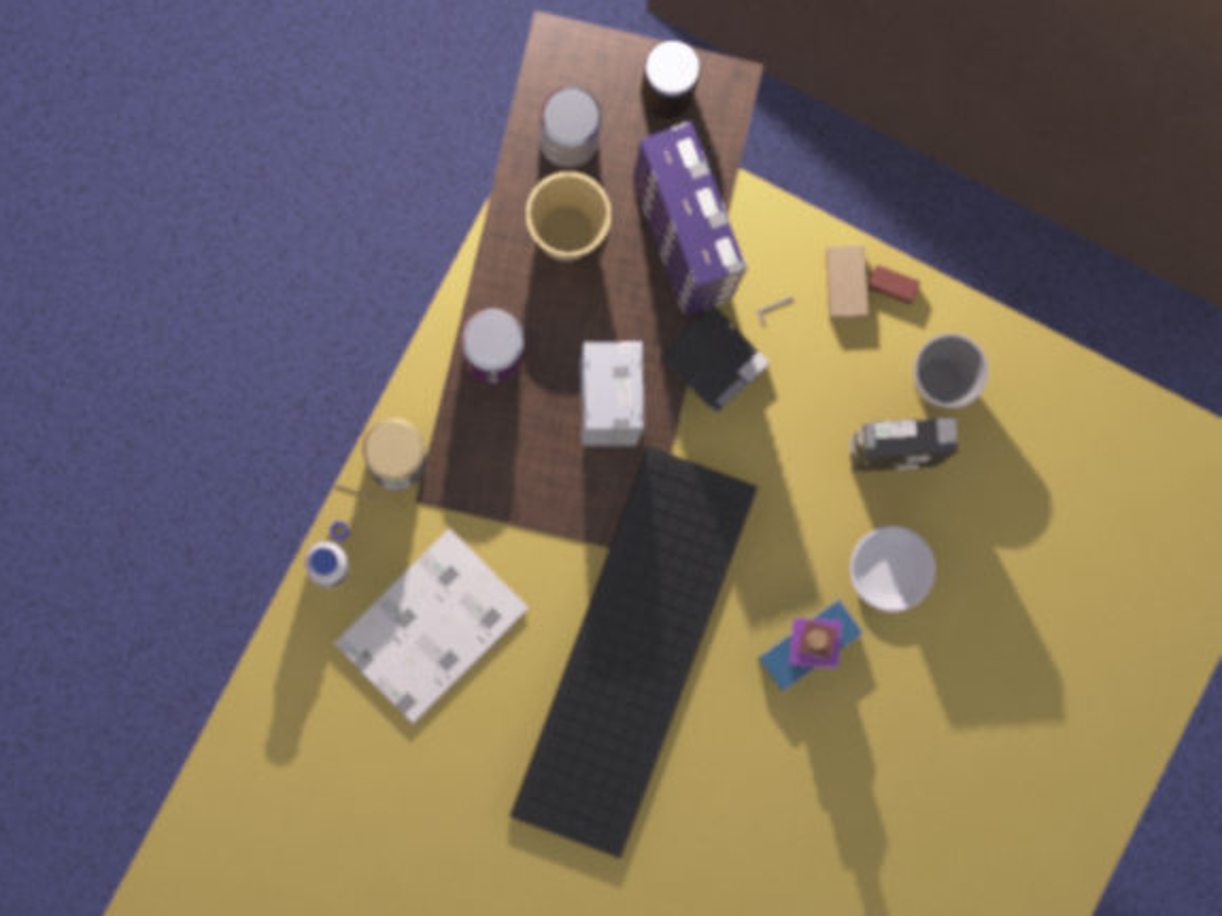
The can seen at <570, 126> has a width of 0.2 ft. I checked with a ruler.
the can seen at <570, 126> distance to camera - 10.7 ft
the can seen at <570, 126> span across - 0.2 ft
